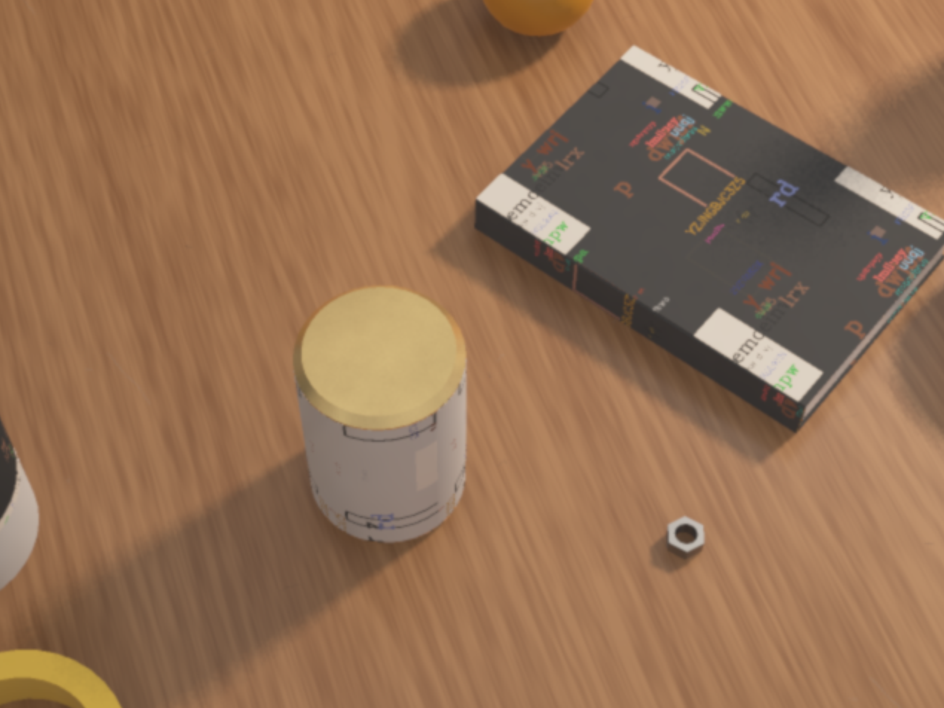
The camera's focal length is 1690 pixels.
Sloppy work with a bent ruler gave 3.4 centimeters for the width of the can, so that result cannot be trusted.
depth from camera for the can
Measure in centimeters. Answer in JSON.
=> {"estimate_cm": 70.1}
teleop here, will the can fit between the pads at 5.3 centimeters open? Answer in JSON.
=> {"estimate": false}
